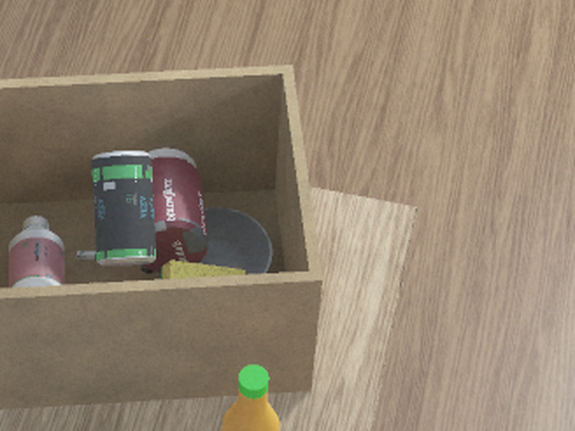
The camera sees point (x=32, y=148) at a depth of 2.39 m.
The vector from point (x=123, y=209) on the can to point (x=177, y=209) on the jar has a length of 0.09 m.
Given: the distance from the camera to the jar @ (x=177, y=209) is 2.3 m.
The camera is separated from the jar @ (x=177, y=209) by 2.3 m.
